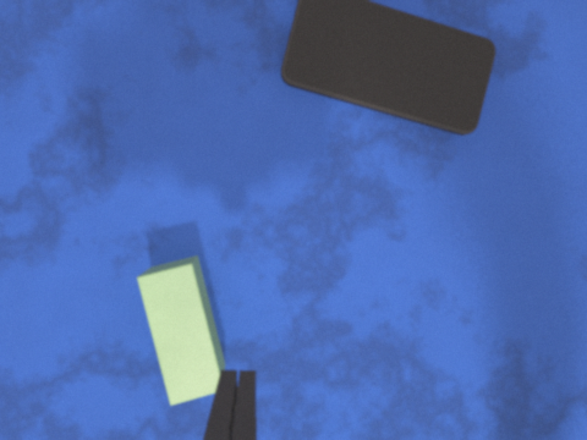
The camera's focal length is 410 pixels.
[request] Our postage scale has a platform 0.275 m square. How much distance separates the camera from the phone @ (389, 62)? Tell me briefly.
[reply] Seen from the camera, the phone @ (389, 62) lies at a depth of 0.298 m.
